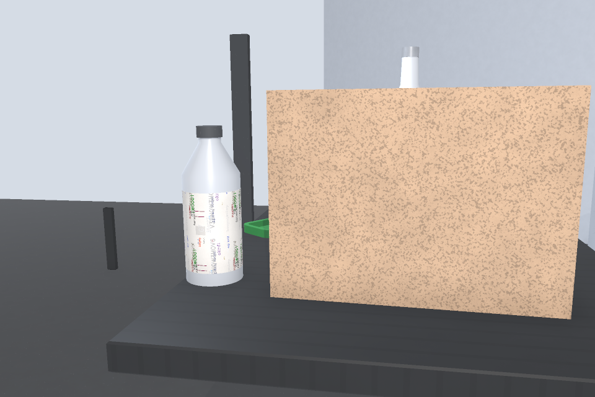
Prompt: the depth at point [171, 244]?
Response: ~403.6 centimetres.

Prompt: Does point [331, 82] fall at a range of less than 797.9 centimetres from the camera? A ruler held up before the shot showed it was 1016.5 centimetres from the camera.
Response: No.

